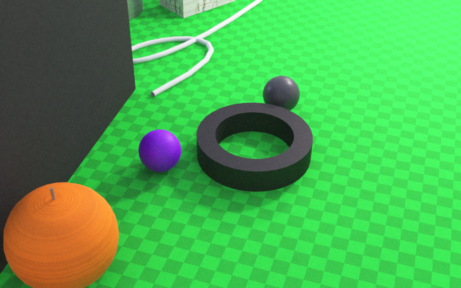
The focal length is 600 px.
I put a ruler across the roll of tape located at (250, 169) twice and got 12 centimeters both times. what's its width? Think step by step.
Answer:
True size ≈ 12.0 cm (from the question)
Answer: 12.0 cm
